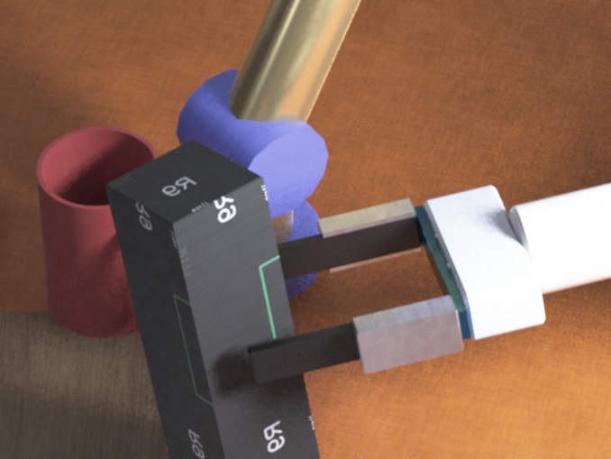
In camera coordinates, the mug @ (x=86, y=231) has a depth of 1.81 meters.
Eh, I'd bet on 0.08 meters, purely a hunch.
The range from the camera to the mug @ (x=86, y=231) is 1.81 meters.
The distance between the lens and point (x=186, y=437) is 1.71 meters.
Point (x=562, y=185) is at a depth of 1.98 meters.
